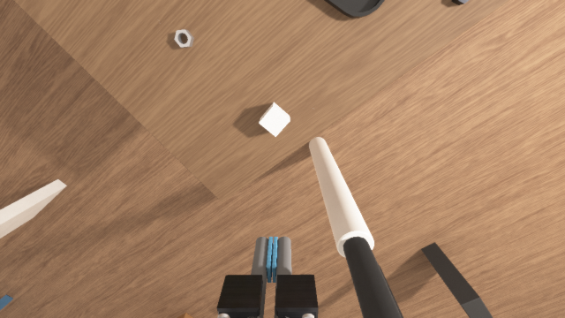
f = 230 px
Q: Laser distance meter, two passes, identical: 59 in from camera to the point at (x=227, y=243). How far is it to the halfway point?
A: 29.5 in.
